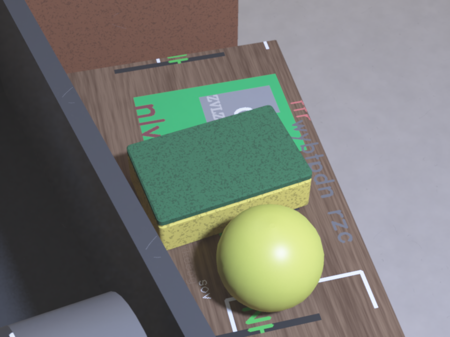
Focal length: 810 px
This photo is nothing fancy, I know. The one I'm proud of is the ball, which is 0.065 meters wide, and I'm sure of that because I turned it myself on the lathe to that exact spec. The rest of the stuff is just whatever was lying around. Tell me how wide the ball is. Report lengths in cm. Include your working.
Physical span = 6.5 cm, as given
So the width is 6.5 cm.
